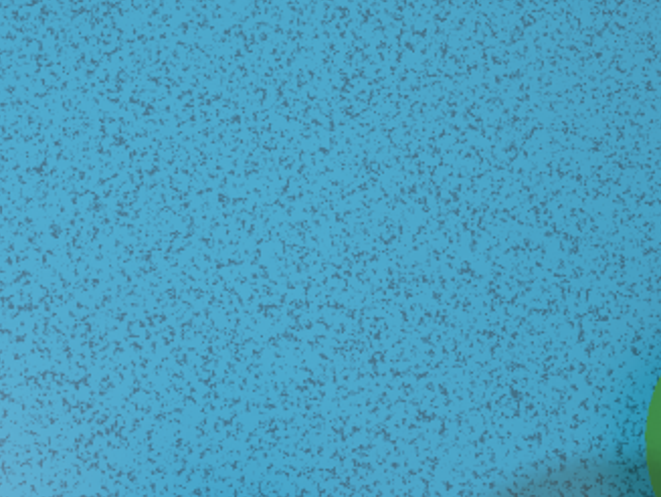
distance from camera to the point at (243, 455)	13.9 centimetres
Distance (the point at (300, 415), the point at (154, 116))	7.4 centimetres
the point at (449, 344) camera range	15.2 centimetres
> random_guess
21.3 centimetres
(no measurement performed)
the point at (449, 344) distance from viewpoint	15.2 centimetres
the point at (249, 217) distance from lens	15.4 centimetres
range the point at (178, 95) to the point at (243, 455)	8.1 centimetres
